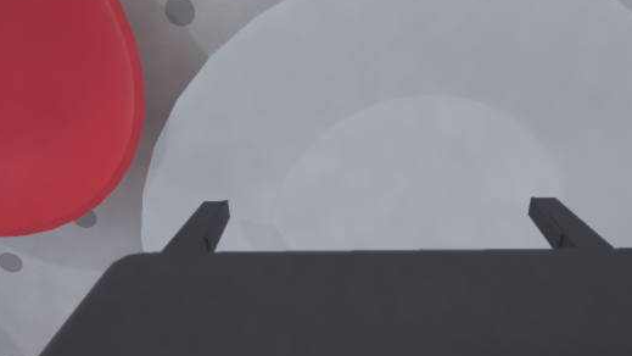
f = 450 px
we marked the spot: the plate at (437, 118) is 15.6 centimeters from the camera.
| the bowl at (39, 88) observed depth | 15.7 centimeters. |
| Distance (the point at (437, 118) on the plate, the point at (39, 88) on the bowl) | 13.7 centimeters. |
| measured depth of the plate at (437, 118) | 15.6 centimeters. |
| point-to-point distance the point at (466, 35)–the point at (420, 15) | 1.7 centimeters. |
